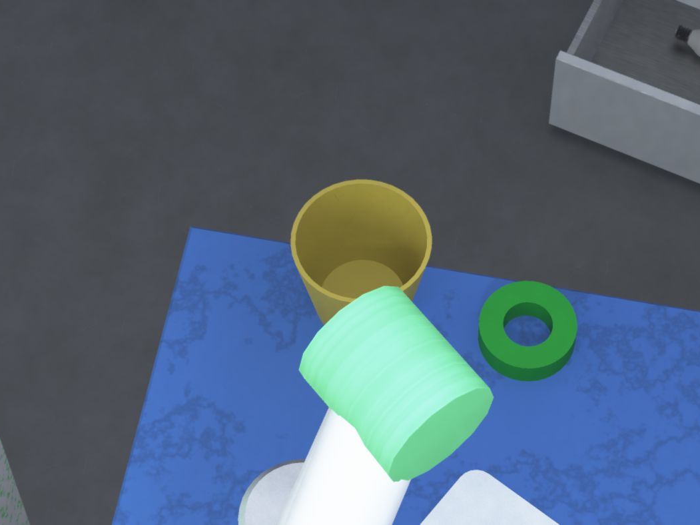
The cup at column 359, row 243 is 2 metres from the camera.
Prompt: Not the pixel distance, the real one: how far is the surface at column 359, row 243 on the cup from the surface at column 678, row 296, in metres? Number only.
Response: 1.3

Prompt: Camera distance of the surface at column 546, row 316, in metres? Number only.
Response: 2

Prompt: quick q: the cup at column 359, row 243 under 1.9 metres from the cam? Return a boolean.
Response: False

